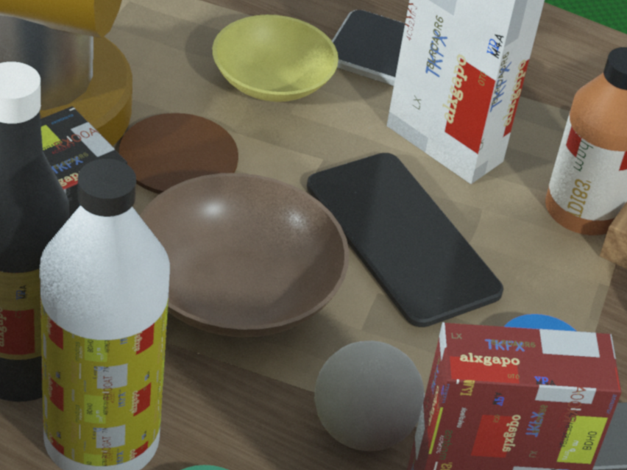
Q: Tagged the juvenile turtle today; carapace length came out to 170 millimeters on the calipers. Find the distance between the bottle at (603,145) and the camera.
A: roughly 1092 millimeters
